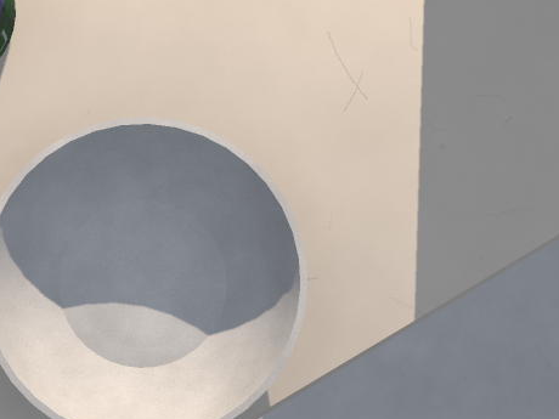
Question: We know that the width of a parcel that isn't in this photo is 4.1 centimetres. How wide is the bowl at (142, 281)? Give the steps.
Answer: Depth ≈ 63.6 cm
Opposite edges: (26, 165), (258, 397)
Size in pixels = √((258 − 26)² + (397 − 165)²) = 328 px
Focal length ≈ 1540 px
True size = depth × size in pixels ÷ focal length = 63.6 × 328 ÷ 1540 = 13.5 cm
